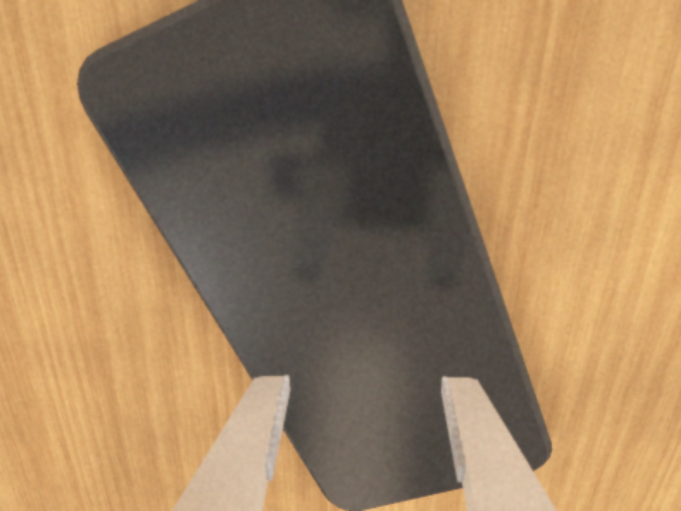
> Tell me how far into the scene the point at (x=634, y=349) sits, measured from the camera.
Approximately 14.5cm
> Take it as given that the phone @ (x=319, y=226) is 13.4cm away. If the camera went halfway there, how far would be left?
6.7cm
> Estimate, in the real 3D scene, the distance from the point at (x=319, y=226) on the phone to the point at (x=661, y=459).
Approximately 13.7cm
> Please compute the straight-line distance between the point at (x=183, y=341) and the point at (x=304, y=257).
Approximately 5.4cm
